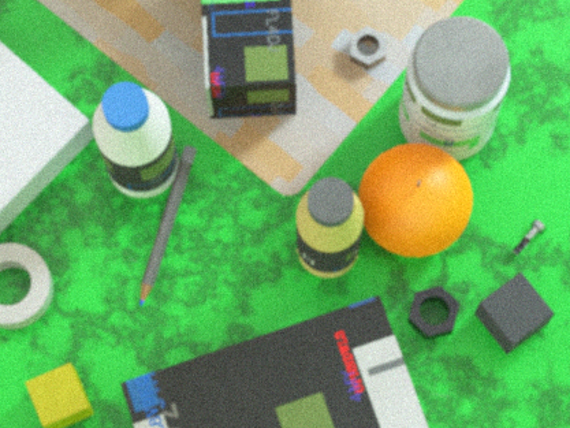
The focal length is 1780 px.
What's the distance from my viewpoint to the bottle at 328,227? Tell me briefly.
The depth of the bottle at 328,227 is 1154 millimetres.

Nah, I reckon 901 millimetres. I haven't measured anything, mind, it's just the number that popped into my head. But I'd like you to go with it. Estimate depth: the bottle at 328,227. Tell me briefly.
The range from the camera to the bottle at 328,227 is 1154 millimetres.

